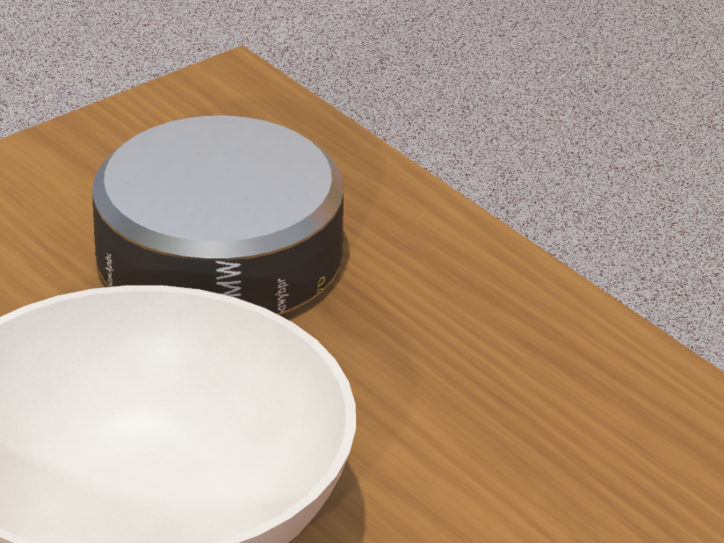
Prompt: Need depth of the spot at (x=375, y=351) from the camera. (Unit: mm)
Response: 904

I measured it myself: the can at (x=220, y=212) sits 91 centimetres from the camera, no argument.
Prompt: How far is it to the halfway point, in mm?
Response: 455

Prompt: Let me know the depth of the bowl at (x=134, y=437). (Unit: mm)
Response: 861

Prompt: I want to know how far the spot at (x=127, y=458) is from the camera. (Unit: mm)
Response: 853

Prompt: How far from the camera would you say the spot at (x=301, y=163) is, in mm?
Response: 935

